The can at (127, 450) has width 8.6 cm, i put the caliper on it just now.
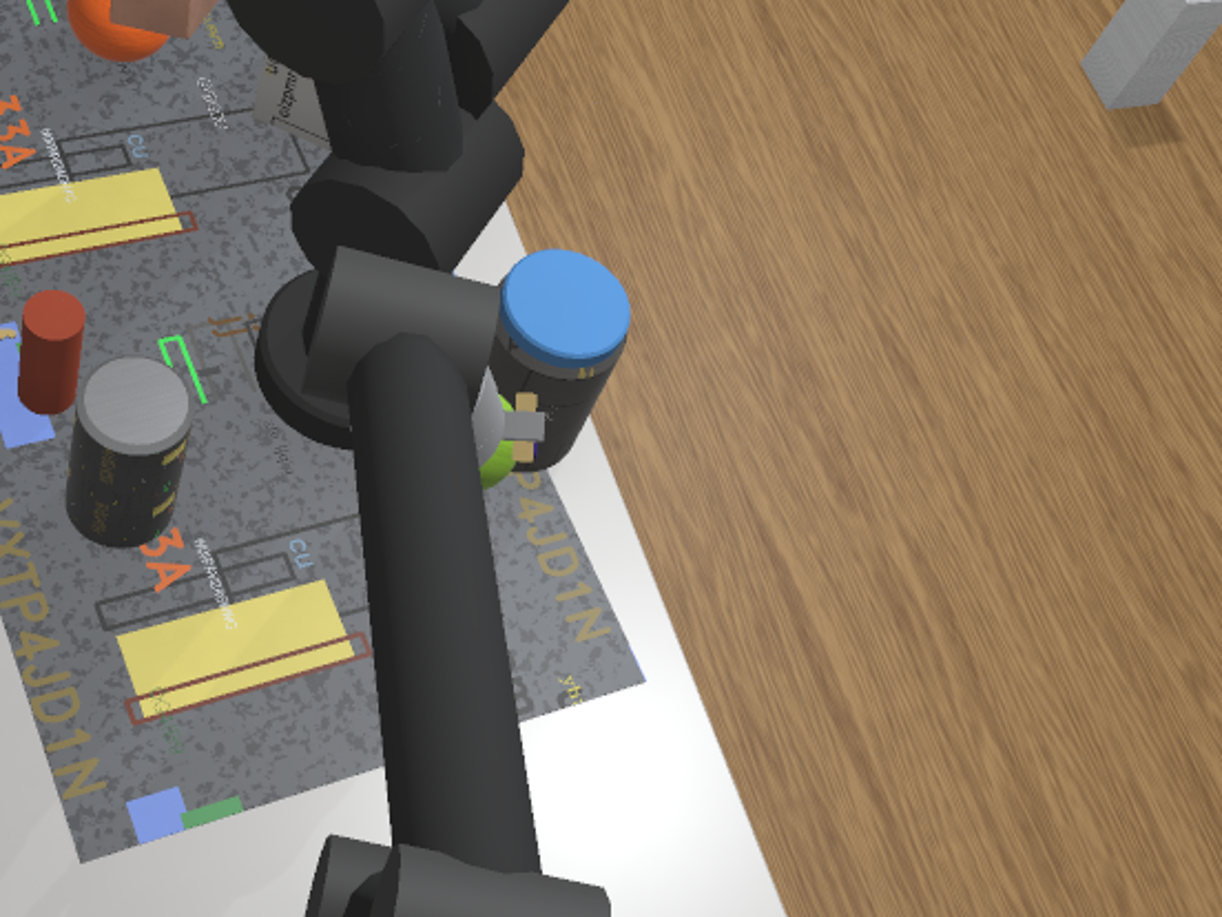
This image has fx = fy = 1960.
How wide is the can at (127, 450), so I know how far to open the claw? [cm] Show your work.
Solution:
True size ~ 8.6 cm (from the question)
There's nothing to calculate: the width is 8.6 cm.
